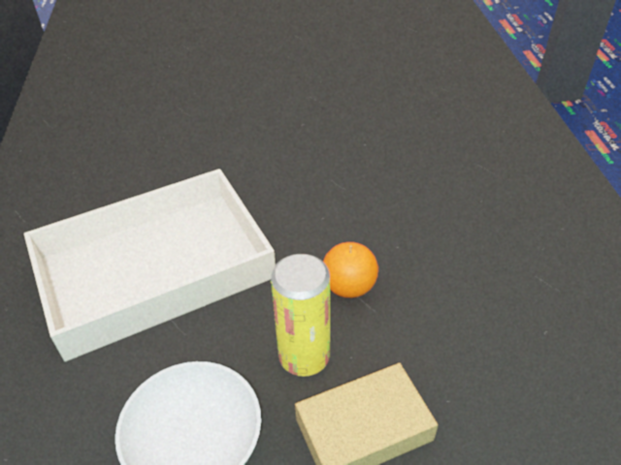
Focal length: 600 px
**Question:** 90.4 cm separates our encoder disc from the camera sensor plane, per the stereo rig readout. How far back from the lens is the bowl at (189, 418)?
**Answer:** 58.1 cm

